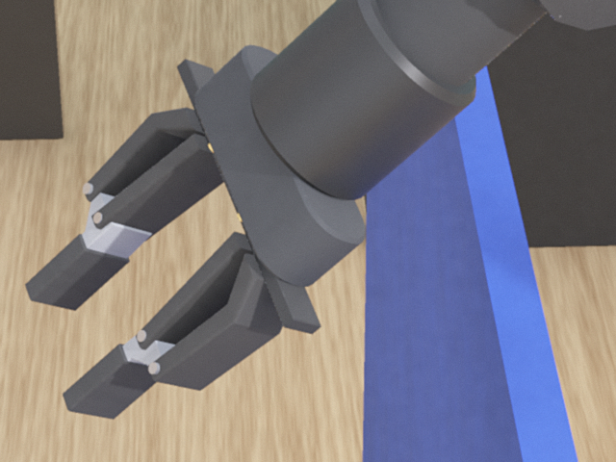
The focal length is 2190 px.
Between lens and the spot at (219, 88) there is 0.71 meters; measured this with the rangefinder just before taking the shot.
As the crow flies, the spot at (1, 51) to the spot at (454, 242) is 1.68 meters.
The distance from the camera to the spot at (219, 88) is 0.71 meters.
